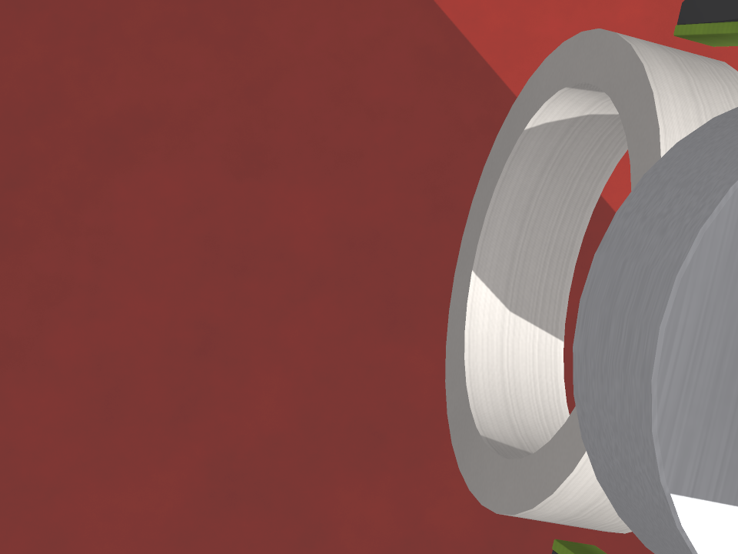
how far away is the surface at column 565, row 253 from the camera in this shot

363 millimeters or so.

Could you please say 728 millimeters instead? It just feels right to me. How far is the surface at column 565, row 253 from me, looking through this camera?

Its depth is about 363 millimeters.

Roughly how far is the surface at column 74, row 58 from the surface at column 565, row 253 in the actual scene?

The distance is about 950 millimeters.

